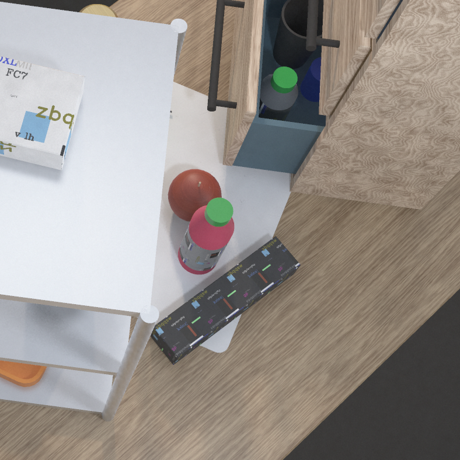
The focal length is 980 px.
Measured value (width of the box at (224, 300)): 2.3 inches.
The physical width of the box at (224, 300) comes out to 2.3 inches.
